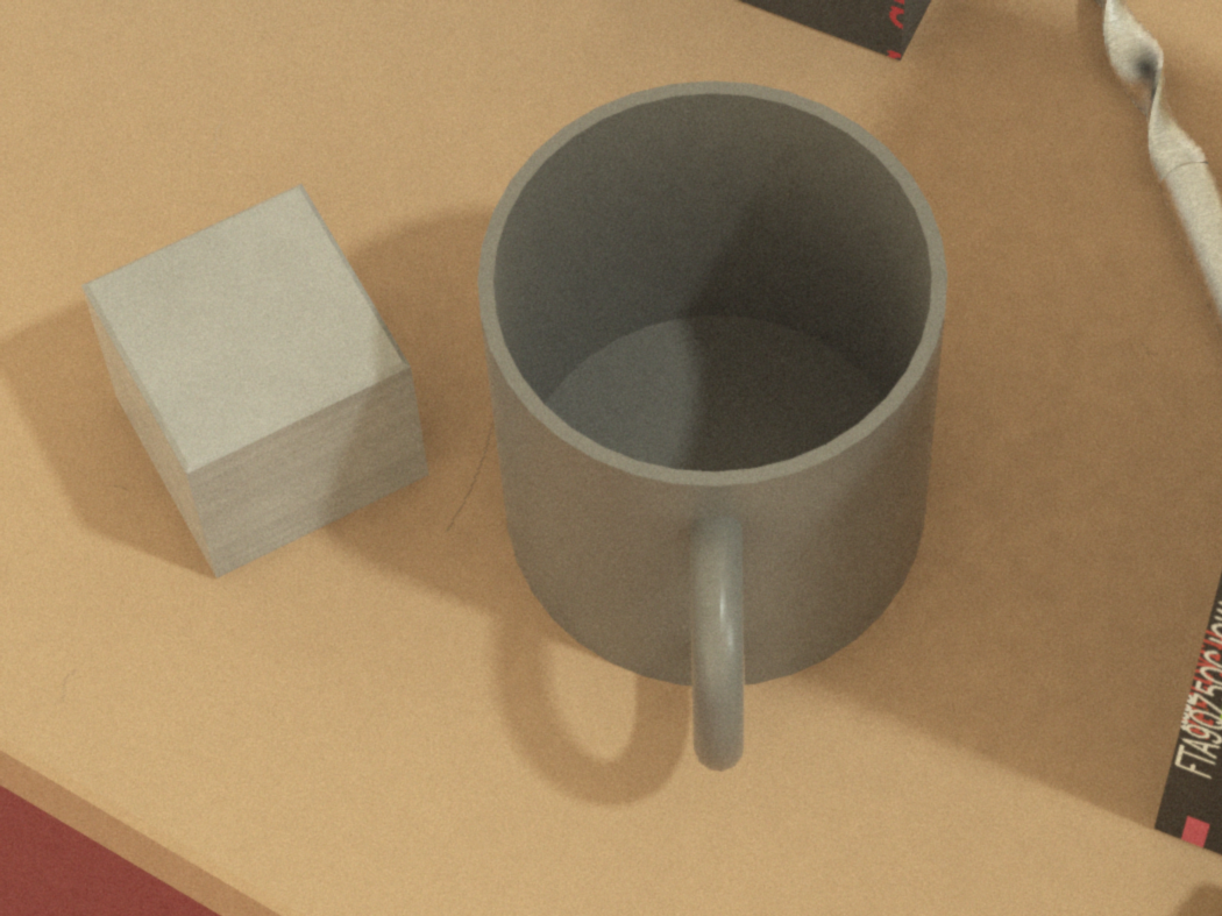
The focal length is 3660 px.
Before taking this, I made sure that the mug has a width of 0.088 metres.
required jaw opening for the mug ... 0.088 metres
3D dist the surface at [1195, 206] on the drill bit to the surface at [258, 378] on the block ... 0.212 metres
